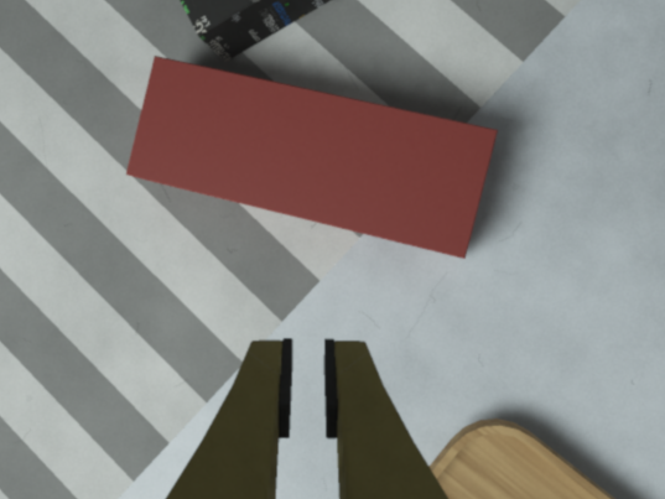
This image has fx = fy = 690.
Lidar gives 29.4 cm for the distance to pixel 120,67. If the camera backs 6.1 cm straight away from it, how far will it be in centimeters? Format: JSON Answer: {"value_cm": 35.5}
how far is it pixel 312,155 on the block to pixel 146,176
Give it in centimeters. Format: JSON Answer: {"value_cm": 6.6}
